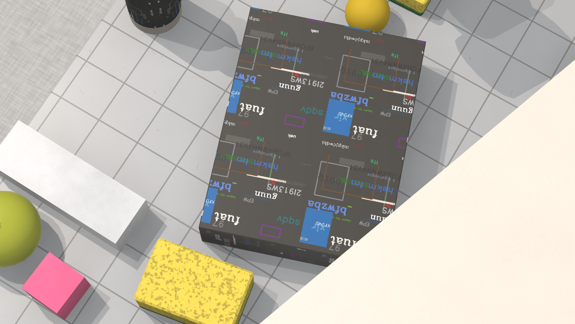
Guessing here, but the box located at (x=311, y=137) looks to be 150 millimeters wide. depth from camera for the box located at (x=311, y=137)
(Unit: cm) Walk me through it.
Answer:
Actual span ≈ 16.3 cm
Endpoints: (223, 122), (403, 159)
Span in pixels = √((403 - 223)² + (159 - 122)²) = 184 px
Focal length ≈ 1150 px
Depth = focal length · actual span / span in pixels = 1150 · 16.3 / 184 = 101.9 cm
